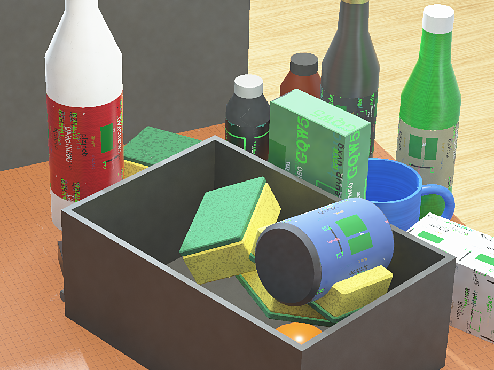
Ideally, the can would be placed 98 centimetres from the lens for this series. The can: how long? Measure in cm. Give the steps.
Distance ≈ 151.9 cm
Edges: (258, 274), (391, 229)
Size in pixels = sqrt((391 - 258)^2 + (274 - 229)^2) = 140 px
Focal length ≈ 1740 px
True size = distance * size in pixels / focal length = 151.9 * 140 / 1740 = 12.2 cm
